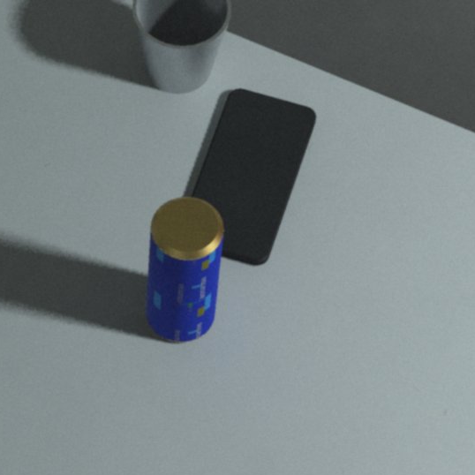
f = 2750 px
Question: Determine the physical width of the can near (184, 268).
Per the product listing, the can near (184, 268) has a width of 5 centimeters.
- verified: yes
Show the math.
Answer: True size ≈ 5.0 cm (given)
So the width is 5.0 cm.
